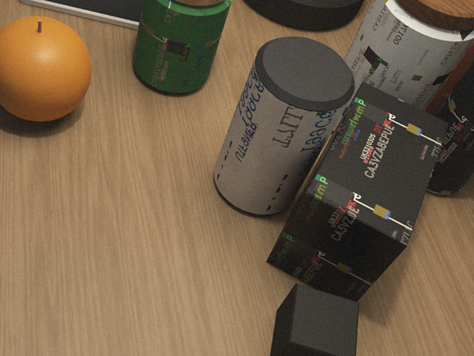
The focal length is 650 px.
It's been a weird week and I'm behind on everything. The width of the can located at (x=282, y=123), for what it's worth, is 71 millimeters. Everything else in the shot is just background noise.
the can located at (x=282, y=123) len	149 millimeters
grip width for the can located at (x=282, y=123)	71 millimeters
